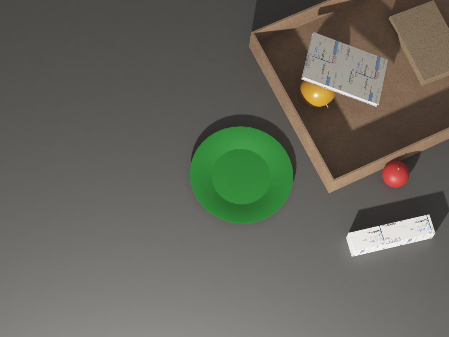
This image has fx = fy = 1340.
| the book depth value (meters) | 3.01 |
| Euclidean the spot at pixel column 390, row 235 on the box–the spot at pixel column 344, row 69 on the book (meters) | 0.39 |
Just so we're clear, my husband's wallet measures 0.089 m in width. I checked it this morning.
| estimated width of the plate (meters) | 0.23 |
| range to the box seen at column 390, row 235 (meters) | 2.93 |
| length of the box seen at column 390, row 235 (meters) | 0.19 |
